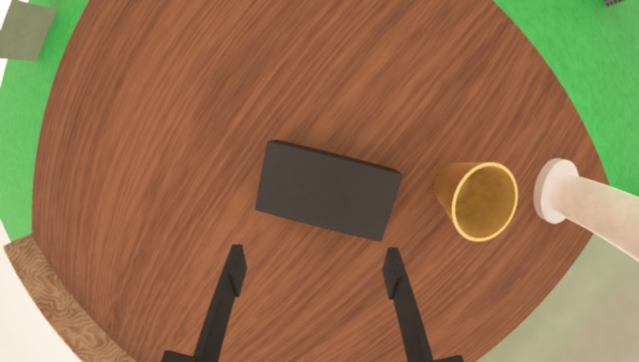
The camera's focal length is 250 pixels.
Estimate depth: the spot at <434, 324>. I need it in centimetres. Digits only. 30.9
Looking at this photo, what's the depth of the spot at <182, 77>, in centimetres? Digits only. 26.8
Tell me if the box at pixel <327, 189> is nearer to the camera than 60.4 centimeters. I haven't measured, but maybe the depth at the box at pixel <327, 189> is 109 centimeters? Yep
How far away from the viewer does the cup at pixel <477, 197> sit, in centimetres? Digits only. 24.7
